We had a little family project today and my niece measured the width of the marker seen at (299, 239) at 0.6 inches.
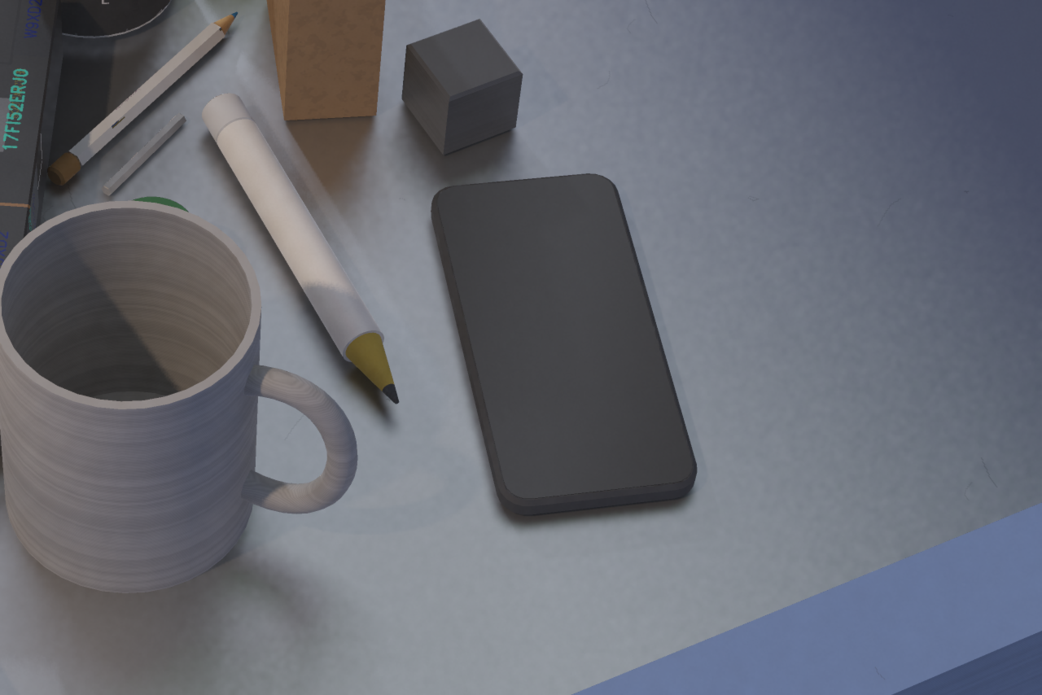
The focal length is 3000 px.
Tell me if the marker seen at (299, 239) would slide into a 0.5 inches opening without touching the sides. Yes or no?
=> No.
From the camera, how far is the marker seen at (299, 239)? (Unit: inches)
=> The depth is 40.2 inches.
